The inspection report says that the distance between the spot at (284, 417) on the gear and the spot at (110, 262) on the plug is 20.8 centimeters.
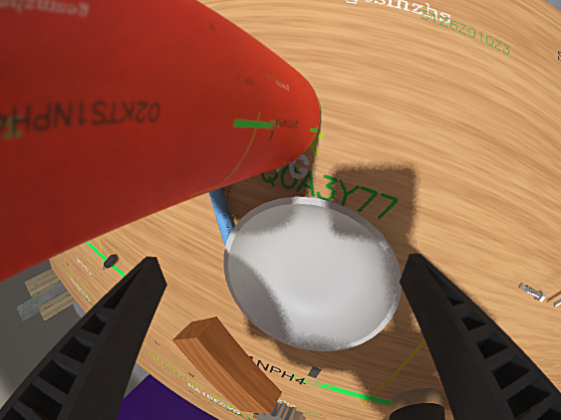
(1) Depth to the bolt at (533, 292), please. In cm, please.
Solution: about 6.9 centimeters
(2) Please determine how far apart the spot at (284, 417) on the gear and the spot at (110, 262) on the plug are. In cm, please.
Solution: 20.8 centimeters
